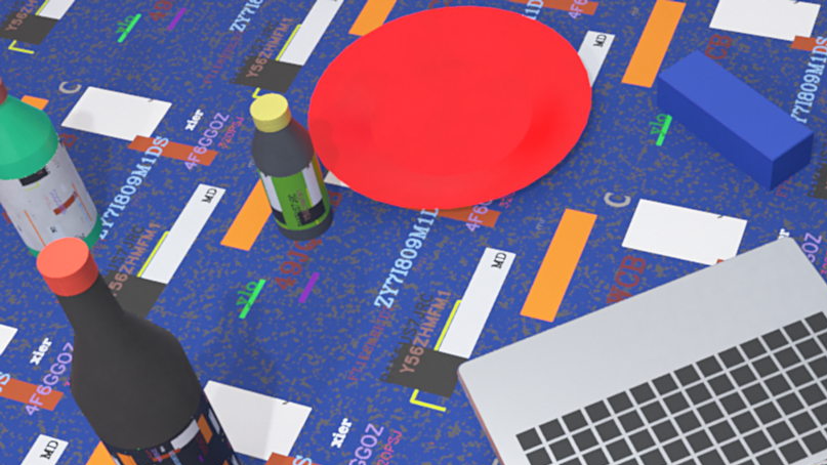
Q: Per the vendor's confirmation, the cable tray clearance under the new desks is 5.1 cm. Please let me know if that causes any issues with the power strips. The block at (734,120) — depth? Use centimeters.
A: about 113.2 cm
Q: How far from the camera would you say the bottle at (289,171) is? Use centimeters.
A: about 108.6 cm
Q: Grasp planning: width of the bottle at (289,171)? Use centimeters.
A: about 5 cm
